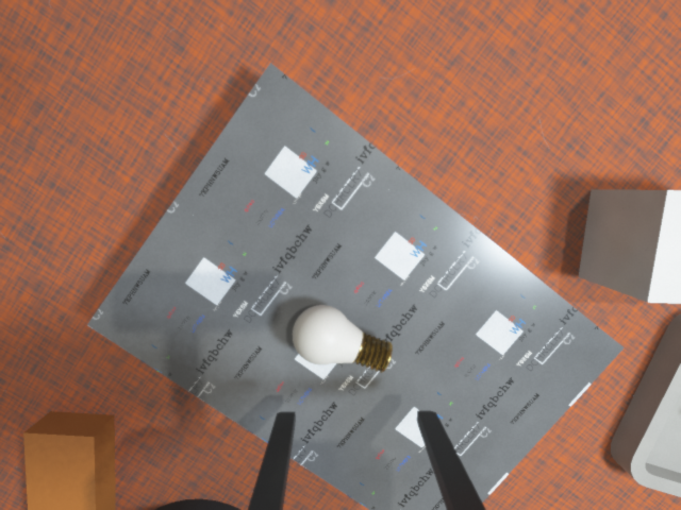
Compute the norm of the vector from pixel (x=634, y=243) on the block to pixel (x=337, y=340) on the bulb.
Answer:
The distance is about 13.2 centimeters.
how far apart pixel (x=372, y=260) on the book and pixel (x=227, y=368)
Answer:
Roughly 8.3 centimeters in a straight line.
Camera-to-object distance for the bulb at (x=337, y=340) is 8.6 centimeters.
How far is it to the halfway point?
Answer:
It works out to 4.3 centimeters.
